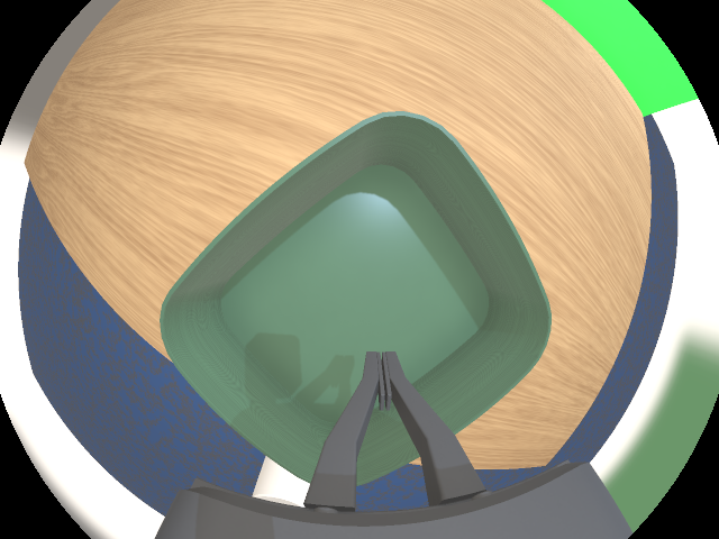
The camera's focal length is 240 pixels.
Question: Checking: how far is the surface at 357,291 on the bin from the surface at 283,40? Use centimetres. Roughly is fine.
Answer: 29 centimetres

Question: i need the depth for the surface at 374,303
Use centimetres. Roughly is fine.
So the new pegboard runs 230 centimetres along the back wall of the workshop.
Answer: 20 centimetres

